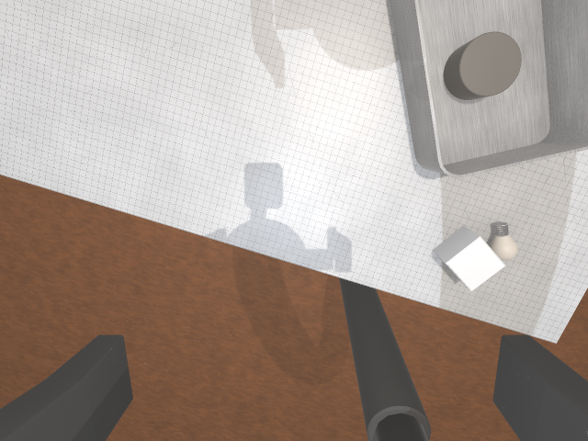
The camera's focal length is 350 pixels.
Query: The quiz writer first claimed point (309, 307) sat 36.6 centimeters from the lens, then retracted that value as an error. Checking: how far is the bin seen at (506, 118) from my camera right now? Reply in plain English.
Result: Its depth is about 40.9 centimeters.
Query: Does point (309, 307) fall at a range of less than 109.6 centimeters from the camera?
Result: no
